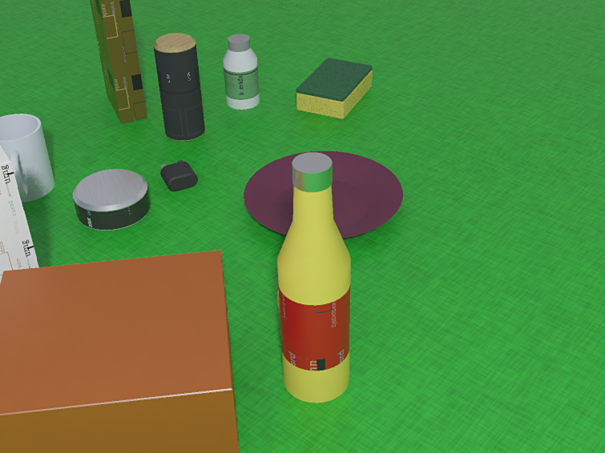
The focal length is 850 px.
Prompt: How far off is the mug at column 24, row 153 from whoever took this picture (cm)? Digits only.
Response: 98.2

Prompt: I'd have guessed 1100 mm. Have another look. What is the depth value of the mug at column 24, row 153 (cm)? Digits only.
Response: 98.2

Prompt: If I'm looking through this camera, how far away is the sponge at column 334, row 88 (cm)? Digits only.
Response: 116.4

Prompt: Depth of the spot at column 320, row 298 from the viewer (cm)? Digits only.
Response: 67.7

